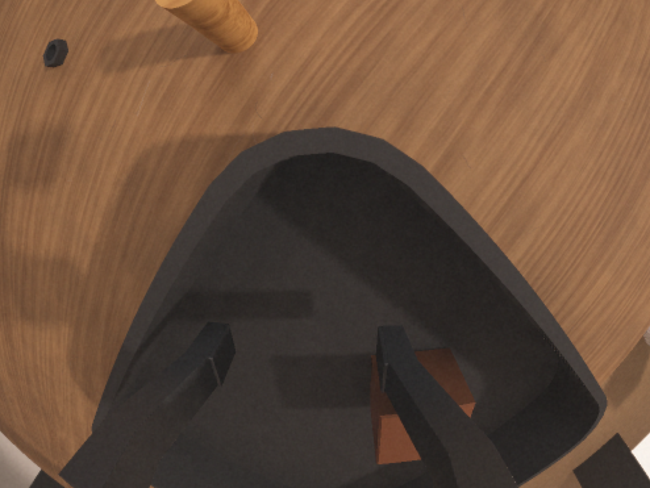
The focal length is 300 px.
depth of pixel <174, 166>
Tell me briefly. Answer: 134 mm, roughly.
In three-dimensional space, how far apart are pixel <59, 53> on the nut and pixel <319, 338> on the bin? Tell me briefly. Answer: Roughly 229 mm.
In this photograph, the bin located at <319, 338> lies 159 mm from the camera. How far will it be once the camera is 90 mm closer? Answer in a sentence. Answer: That comes to 69 mm.
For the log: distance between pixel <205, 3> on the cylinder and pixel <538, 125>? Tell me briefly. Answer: Straight line: 154 mm.
